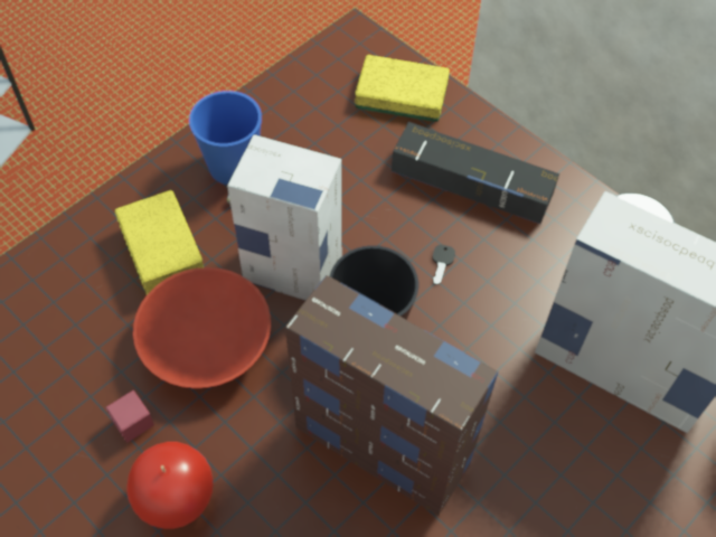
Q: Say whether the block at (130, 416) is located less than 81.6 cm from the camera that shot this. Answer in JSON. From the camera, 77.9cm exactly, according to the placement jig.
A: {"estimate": true}
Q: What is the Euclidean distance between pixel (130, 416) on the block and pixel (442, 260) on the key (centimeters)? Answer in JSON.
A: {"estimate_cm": 31.1}
